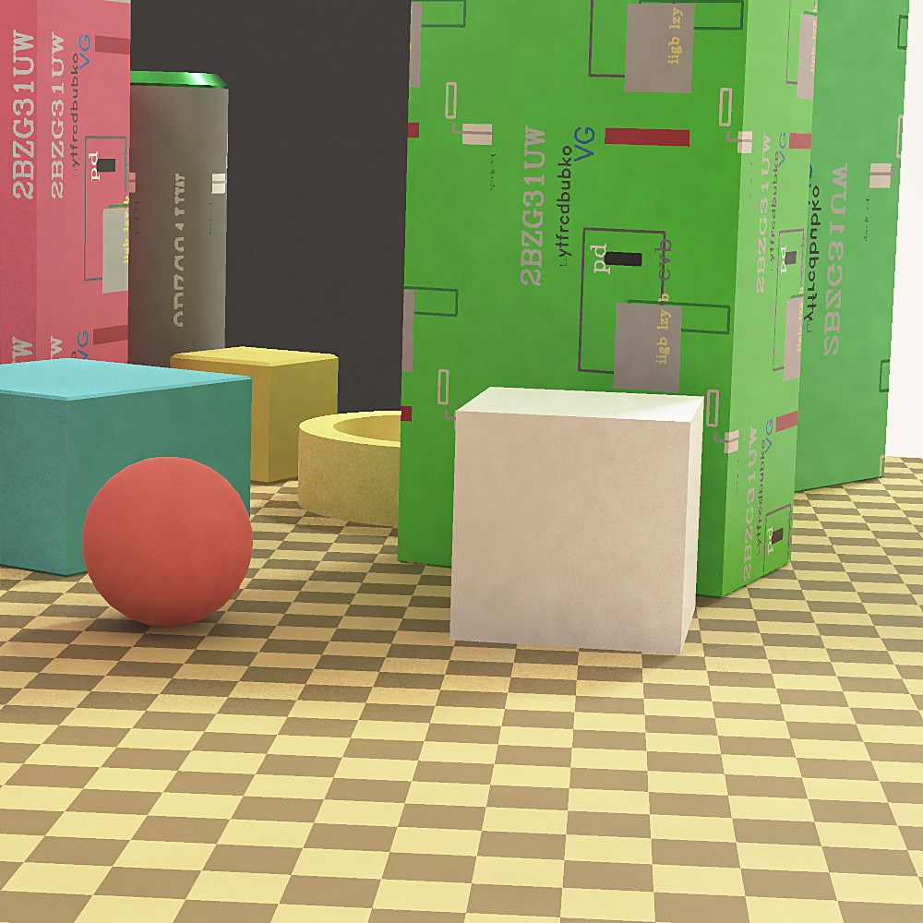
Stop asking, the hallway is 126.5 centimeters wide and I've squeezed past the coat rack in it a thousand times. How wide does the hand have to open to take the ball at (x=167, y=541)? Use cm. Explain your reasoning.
Distance from the camera ≈ 55.2 cm
Edge pixels: (82, 541), (252, 541)
Apparent size = 252 − 82 = 170 px
Focal length ≈ 2380 px
True size = distance from the camera × apparent size ÷ focal length = 55.2 × 170 ÷ 2380 = 3.9 cm
